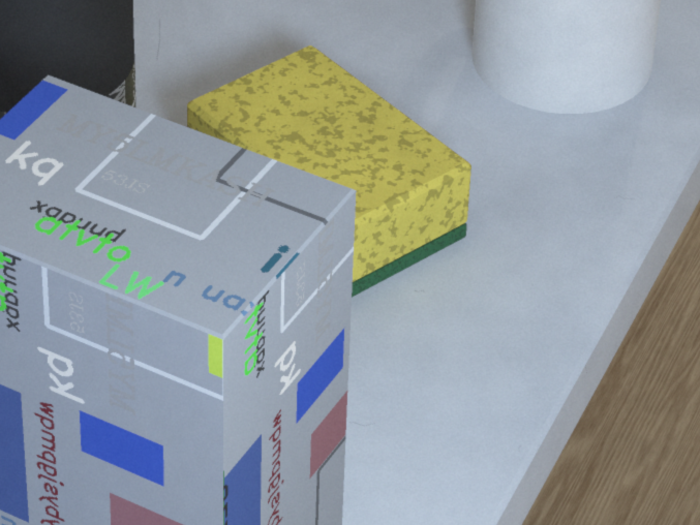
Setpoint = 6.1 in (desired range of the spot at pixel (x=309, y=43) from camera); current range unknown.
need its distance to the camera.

42.1 in.

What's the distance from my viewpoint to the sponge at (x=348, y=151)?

38 in.

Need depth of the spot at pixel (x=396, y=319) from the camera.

37.5 in.

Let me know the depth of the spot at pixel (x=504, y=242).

38.8 in.

